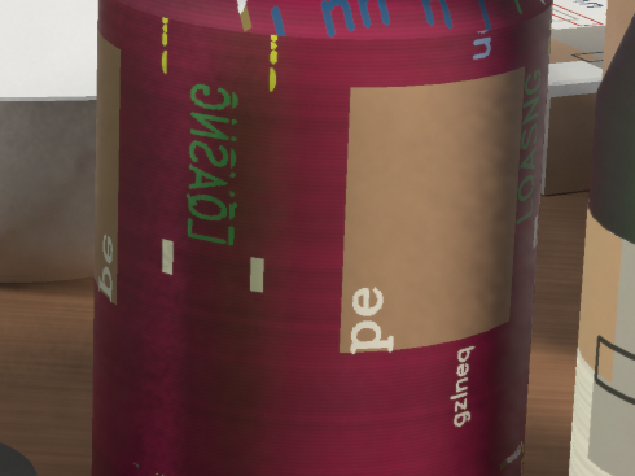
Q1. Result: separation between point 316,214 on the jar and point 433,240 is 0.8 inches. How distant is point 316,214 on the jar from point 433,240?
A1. 0.8 inches.

